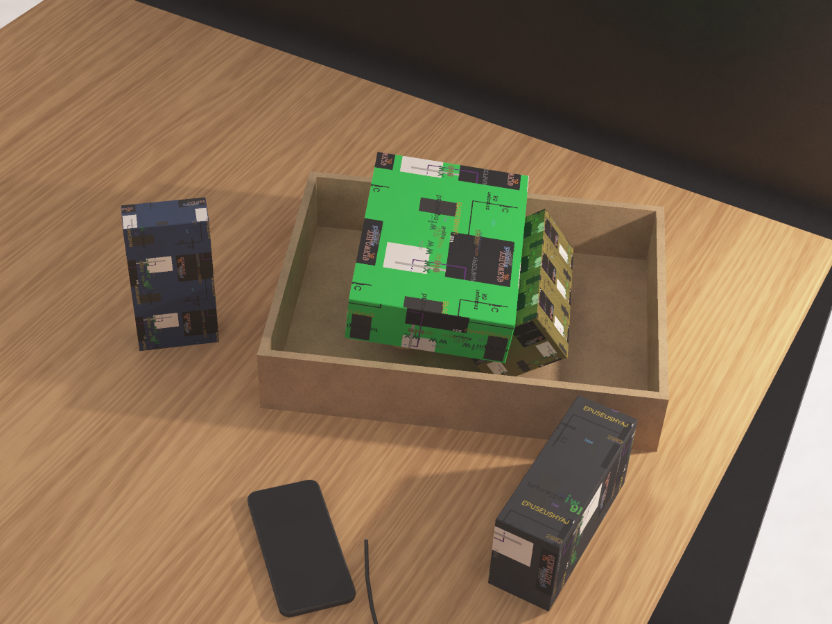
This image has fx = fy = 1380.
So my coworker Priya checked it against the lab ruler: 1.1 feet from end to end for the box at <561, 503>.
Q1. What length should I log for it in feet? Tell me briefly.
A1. The true length of the box at <561, 503>, not its pixel size, is 1.1 feet.

